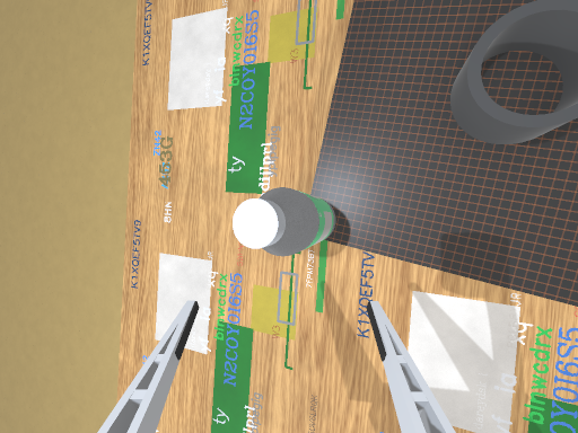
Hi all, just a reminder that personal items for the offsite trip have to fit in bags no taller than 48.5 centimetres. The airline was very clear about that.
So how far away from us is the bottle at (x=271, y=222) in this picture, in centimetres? 14.7
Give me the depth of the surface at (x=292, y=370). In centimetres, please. 30
